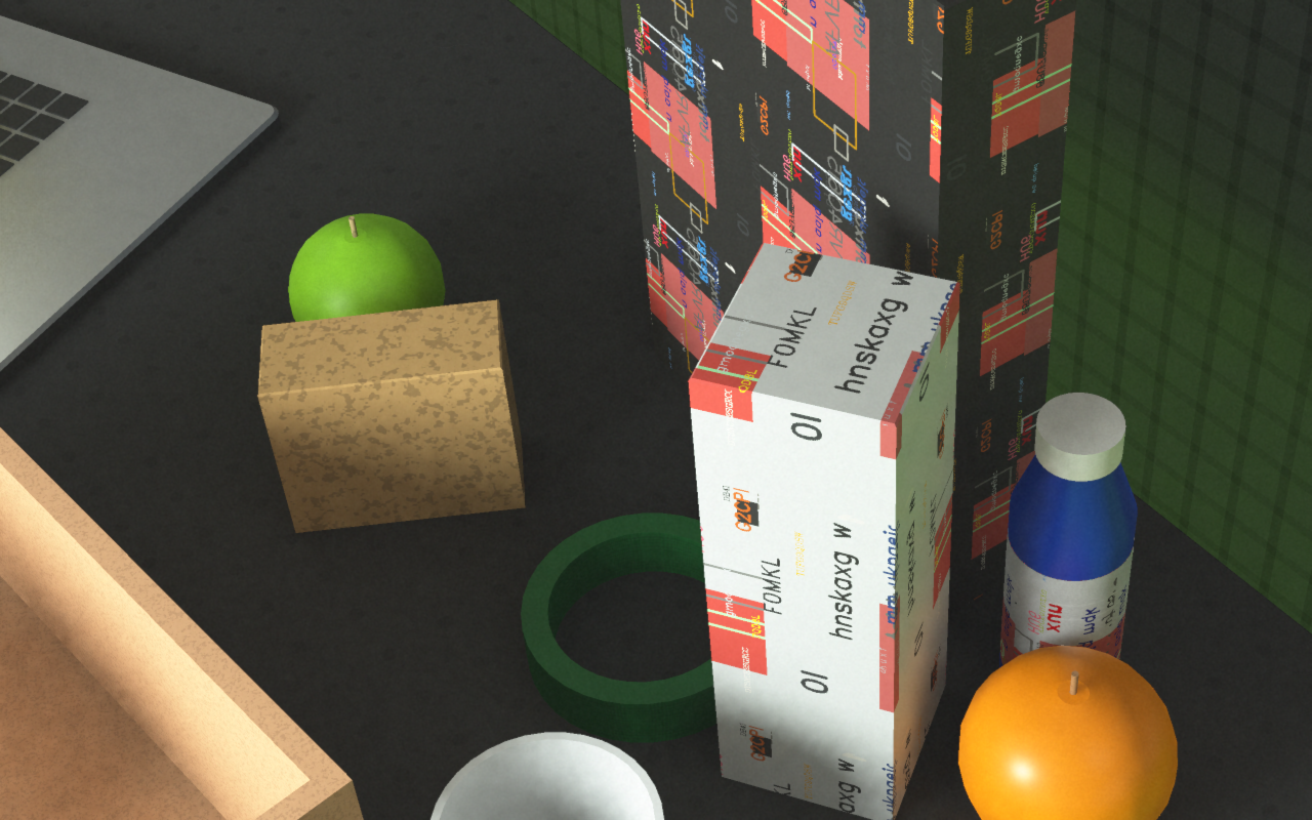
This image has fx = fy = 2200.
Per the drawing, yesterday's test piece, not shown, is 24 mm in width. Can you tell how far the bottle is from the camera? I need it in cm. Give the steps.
Real size ≈ 4.4 cm
Endpoints: (1007, 527), (1134, 537)
Apparent size = √((1134 − 1007)² + (537 − 527)²) = 127 px
Distance = focal length × real size / apparent size = 2200 × 4.4 / 127 = 76.2 cm
